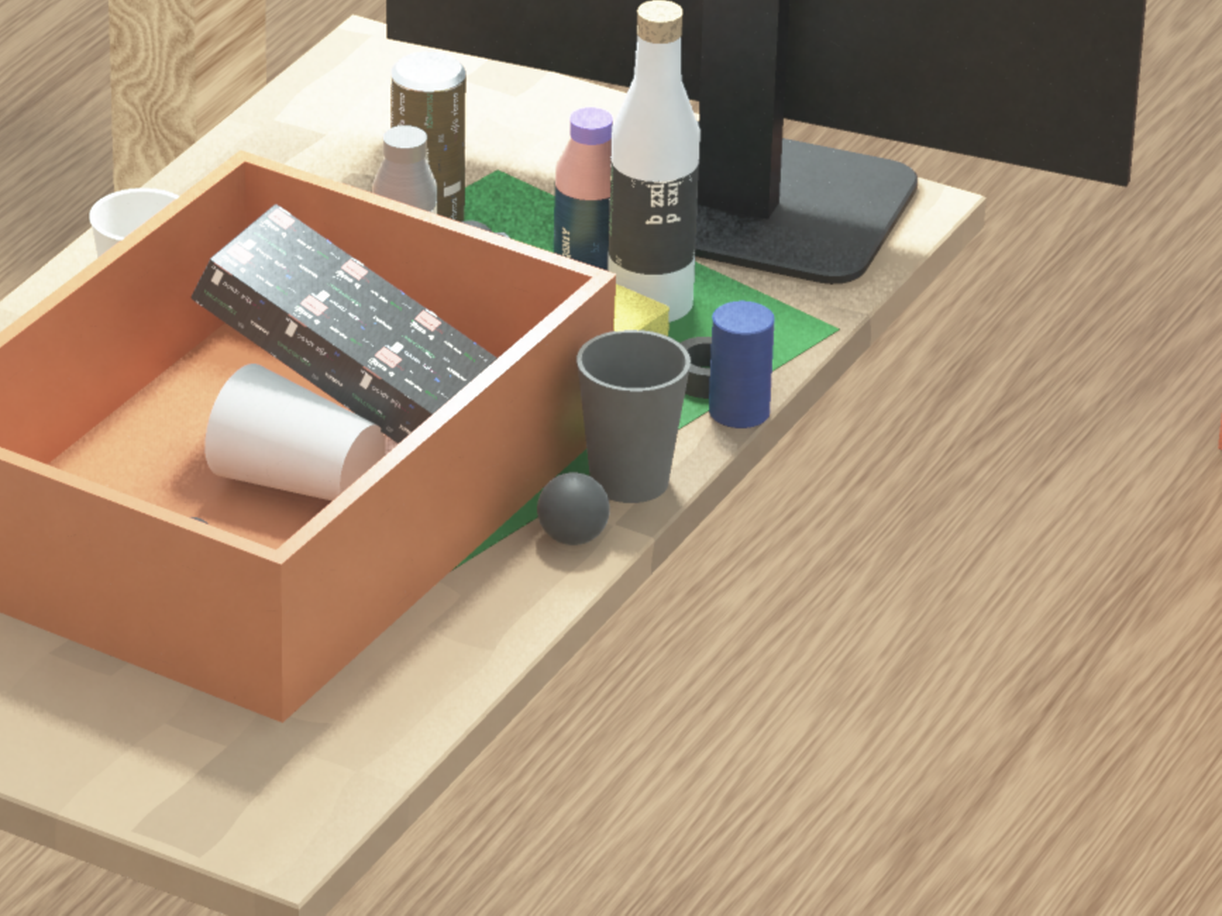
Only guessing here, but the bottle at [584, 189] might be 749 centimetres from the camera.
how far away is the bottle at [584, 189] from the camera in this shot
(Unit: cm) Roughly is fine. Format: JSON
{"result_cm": 366}

